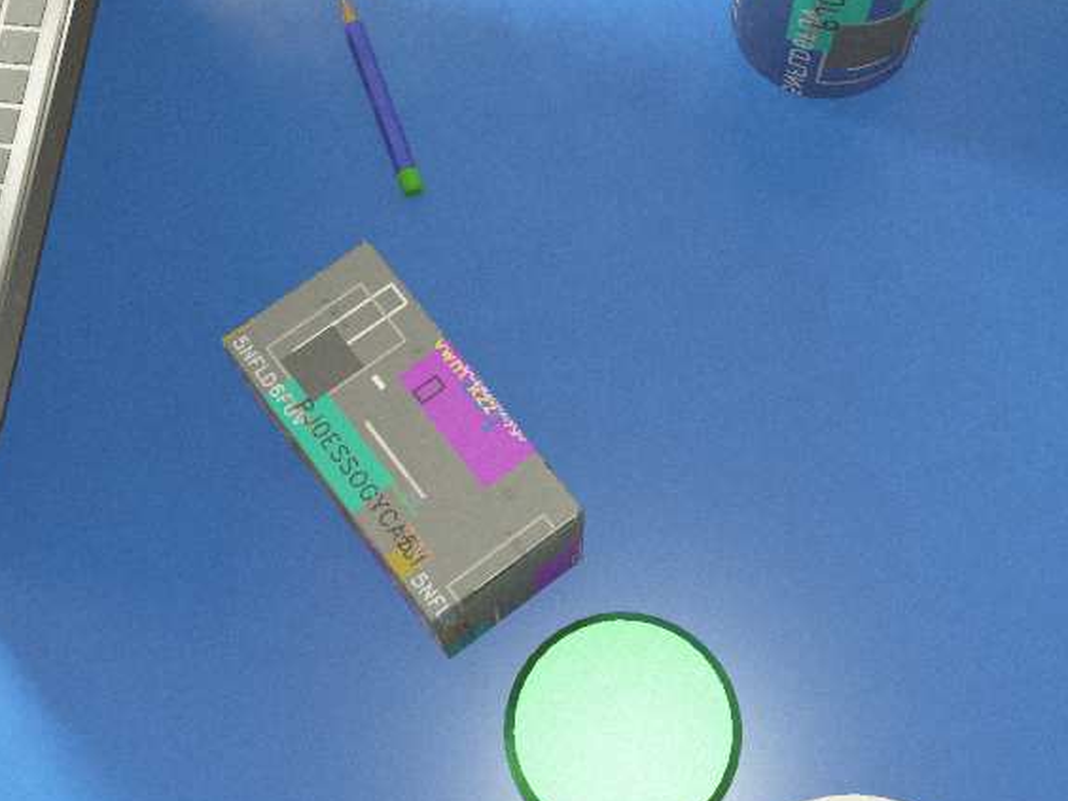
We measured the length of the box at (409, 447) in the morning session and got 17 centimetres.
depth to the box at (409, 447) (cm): 62
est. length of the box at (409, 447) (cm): 17
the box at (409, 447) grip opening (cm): 8
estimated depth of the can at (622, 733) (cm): 63
